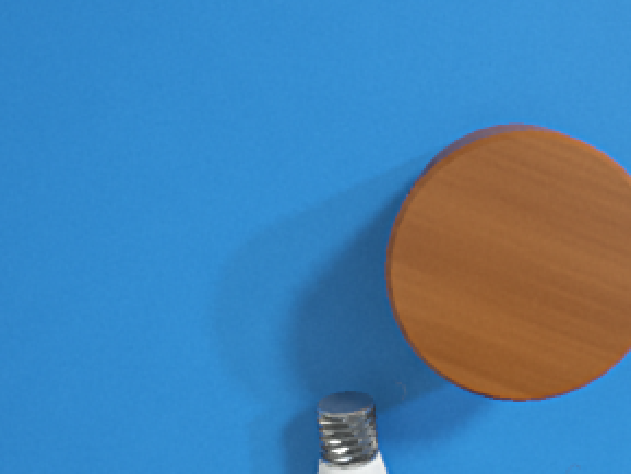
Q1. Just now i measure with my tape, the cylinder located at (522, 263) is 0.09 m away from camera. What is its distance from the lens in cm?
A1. 9cm

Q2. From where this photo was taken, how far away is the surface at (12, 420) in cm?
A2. Around 13.9cm

